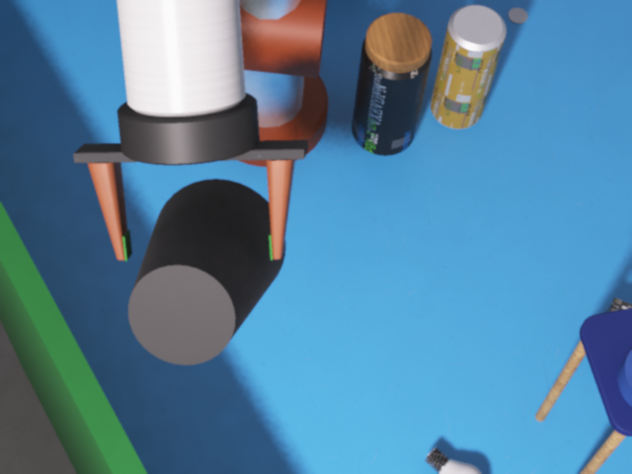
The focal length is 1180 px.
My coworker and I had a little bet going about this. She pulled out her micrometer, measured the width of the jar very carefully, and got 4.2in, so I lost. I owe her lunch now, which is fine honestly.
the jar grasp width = 4.2in
